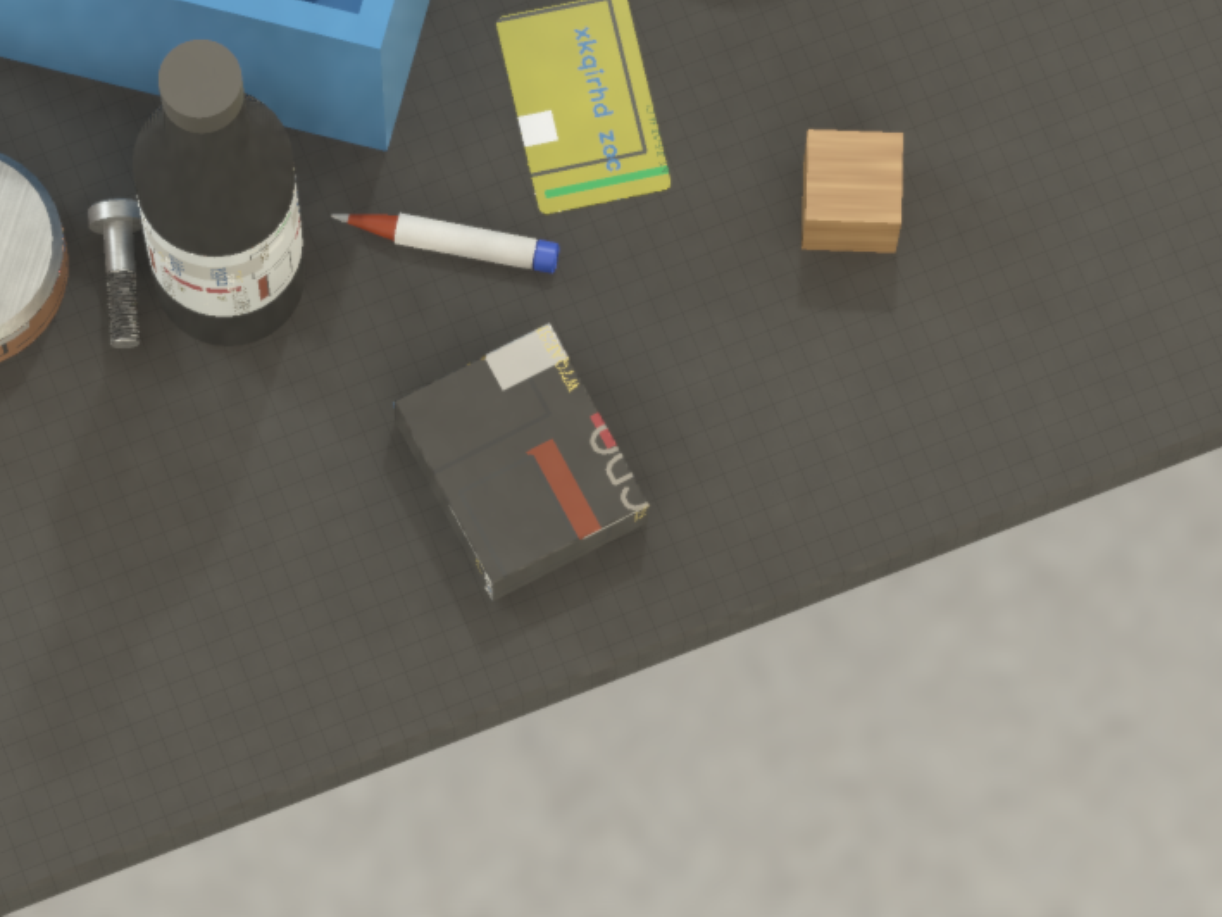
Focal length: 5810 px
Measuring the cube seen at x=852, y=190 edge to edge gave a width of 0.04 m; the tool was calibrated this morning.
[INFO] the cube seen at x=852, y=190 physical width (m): 0.04
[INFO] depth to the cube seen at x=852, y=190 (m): 2.4
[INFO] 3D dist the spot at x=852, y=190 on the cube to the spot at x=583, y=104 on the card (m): 0.13
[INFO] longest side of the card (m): 0.09
